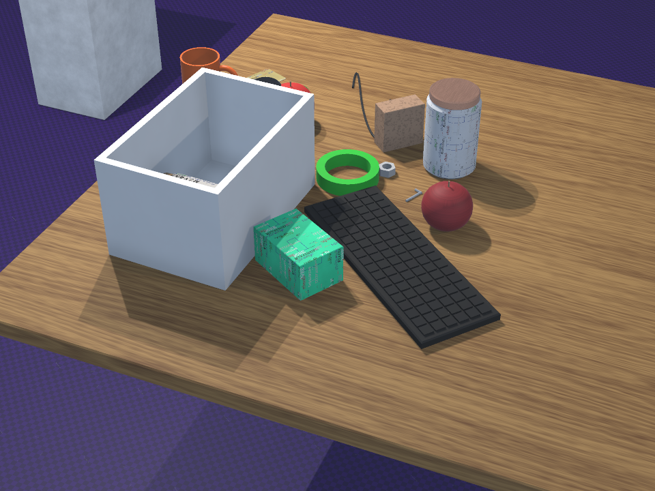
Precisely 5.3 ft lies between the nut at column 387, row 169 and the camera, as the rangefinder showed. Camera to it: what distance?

5.3 ft, going by the figure you gave.

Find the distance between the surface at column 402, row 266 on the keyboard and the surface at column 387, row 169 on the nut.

Straight line: 0.8 ft.

